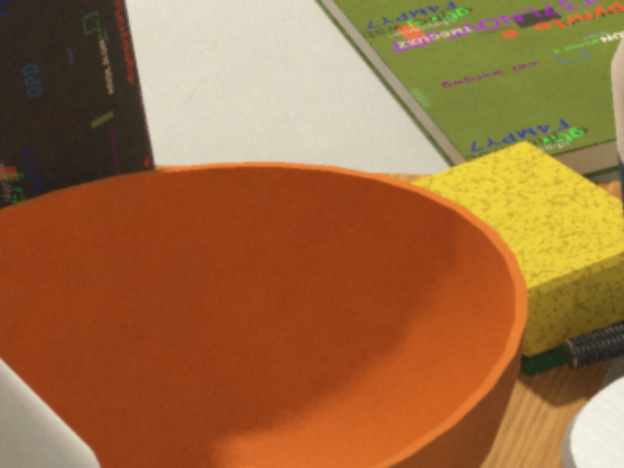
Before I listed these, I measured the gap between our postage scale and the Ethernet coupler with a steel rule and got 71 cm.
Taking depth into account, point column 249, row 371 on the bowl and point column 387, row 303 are 4.9 cm apart.
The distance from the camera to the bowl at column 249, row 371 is 77.9 cm.
